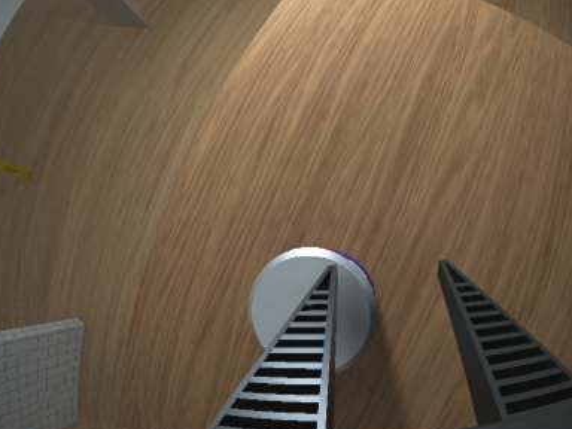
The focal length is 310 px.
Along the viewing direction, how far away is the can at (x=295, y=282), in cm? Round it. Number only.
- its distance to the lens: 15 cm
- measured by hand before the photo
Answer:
15
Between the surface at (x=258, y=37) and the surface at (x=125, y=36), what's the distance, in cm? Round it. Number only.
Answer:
139
